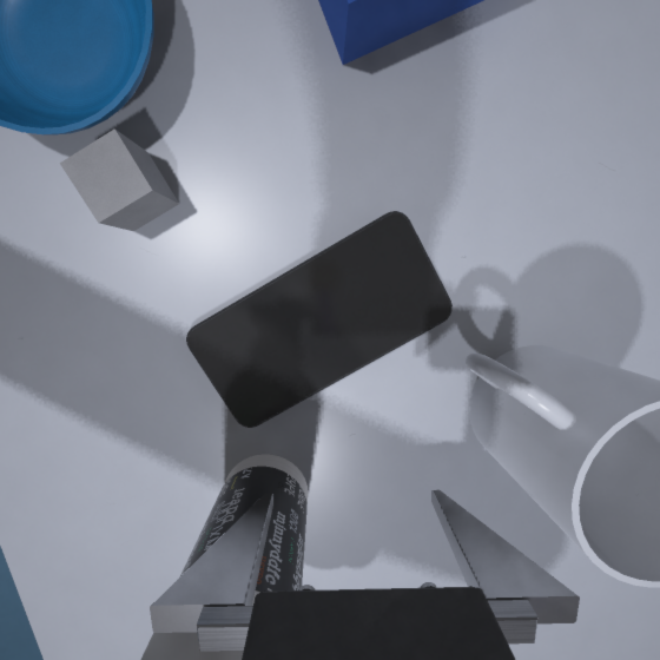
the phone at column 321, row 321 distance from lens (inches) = 8.4
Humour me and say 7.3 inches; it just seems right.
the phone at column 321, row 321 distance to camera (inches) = 8.4
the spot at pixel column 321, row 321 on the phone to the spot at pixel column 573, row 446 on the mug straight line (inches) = 5.5
